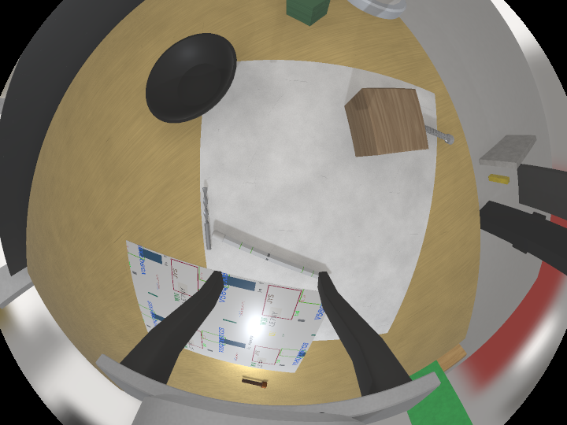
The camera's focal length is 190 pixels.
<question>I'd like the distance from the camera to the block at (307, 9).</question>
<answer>Around 0.113 metres</answer>
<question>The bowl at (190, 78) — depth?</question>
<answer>Around 0.153 metres</answer>
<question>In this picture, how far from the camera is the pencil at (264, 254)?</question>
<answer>Around 0.196 metres</answer>
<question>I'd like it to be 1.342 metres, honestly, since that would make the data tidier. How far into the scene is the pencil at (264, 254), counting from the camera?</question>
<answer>Around 0.196 metres</answer>
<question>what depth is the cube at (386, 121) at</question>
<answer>Around 0.118 metres</answer>
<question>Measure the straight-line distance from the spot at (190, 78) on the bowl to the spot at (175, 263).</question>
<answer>Around 0.221 metres</answer>
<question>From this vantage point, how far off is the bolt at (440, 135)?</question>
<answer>Around 0.156 metres</answer>
